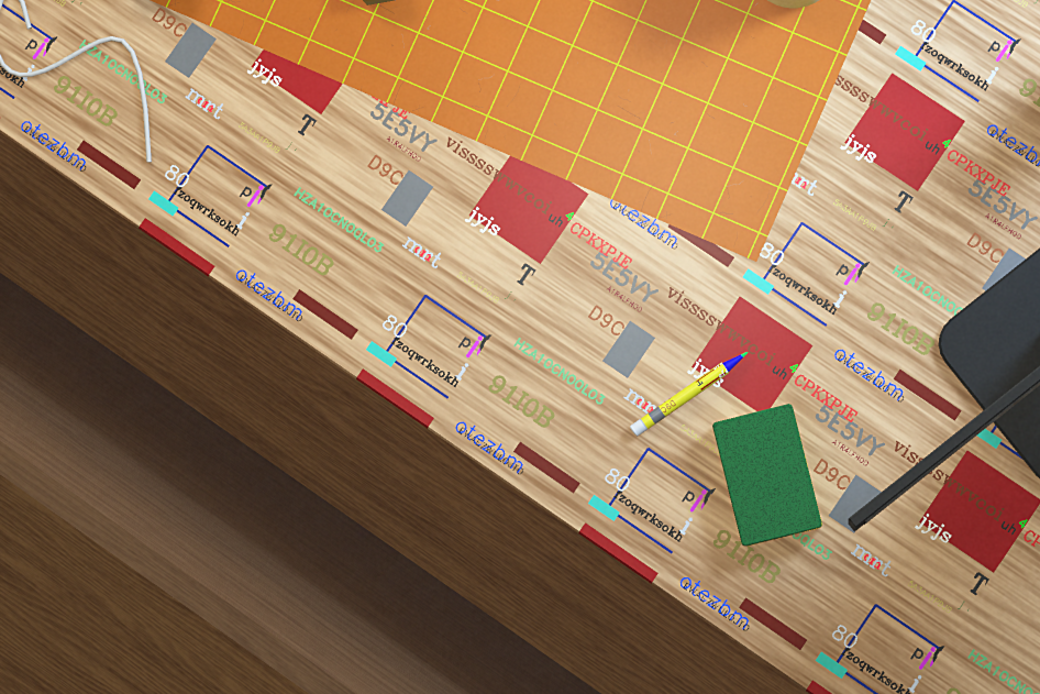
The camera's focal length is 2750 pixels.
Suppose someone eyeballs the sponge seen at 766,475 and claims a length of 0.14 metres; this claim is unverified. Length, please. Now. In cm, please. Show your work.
Depth ≈ 226.1 cm
Edges: (752, 413), (782, 536)
Span in the image = sqrt((782 - 752)^2 + (536 - 413)^2) = 127 px
Physical span = depth * span in the image / focal length = 226.1 * 127 / 2750 = 10.4 cm
